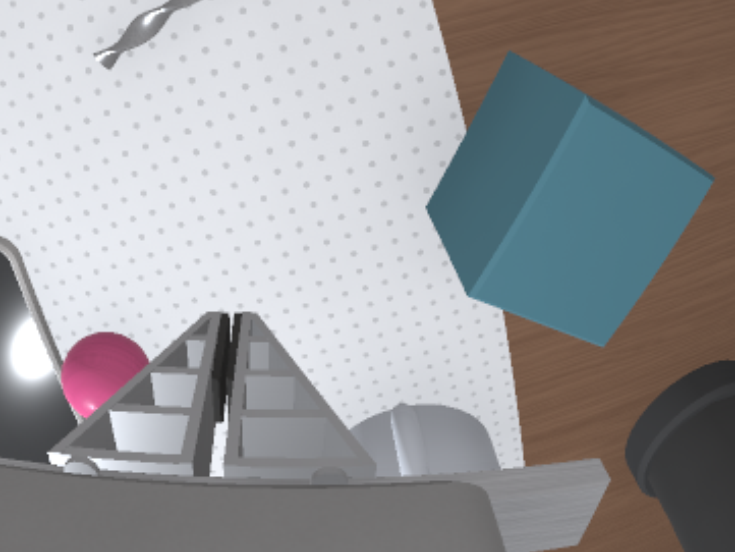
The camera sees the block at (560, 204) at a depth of 16cm.
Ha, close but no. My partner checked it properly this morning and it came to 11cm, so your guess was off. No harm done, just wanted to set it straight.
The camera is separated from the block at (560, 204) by 11cm.
